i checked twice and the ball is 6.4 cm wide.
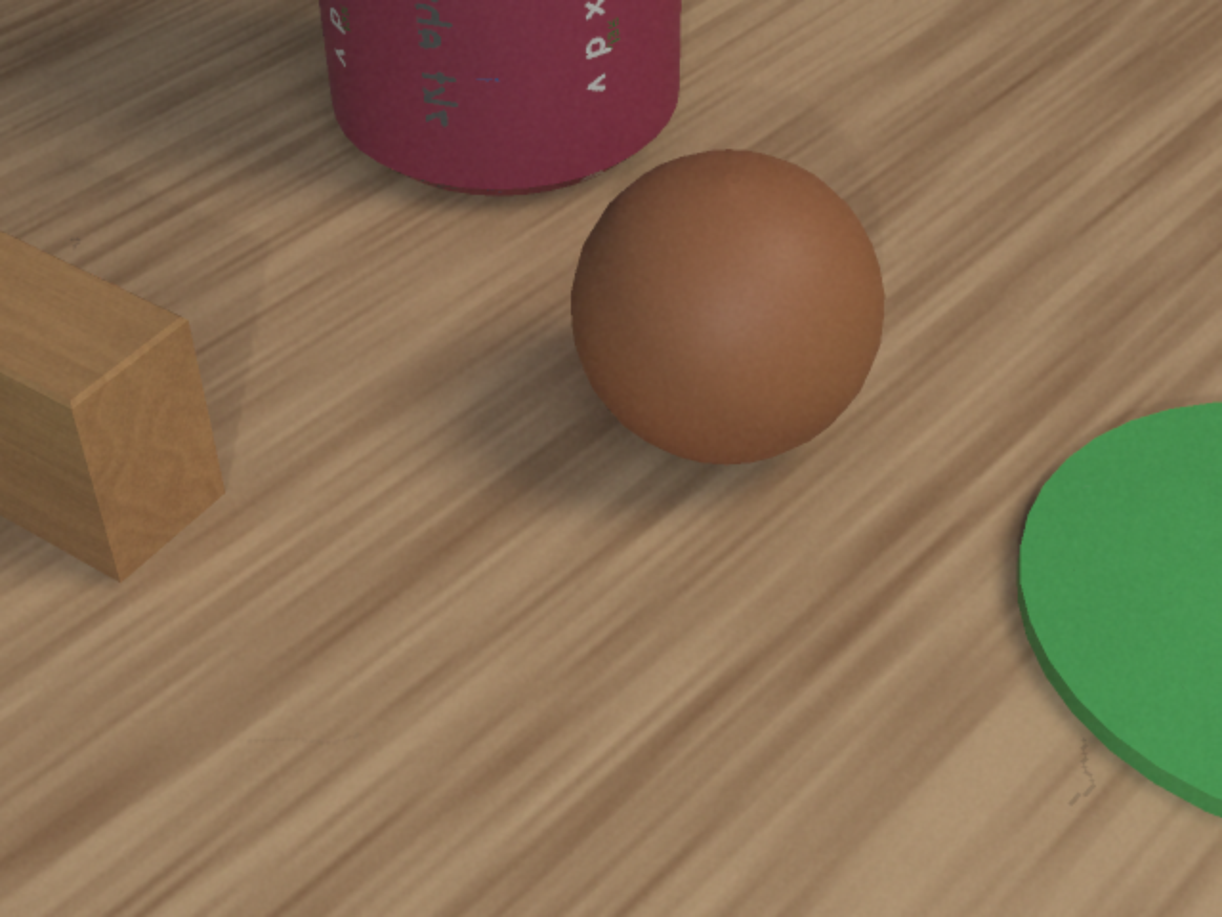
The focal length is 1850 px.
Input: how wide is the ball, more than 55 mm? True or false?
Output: True.
